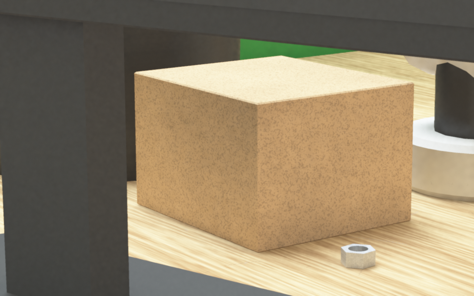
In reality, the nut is 0.7 in wide.
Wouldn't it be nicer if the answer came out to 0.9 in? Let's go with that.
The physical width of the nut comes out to 0.7 in.
